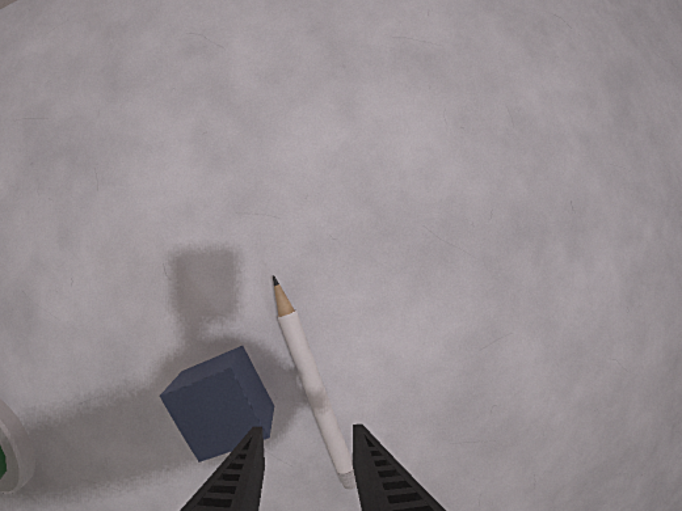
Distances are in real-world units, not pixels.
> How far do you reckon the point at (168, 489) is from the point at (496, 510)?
Roughly 24.9 cm in a straight line.
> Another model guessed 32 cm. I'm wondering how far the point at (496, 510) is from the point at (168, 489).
About 24.9 cm.
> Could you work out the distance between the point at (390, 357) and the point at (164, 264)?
14.8 cm
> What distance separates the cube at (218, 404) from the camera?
18 cm, roughly.
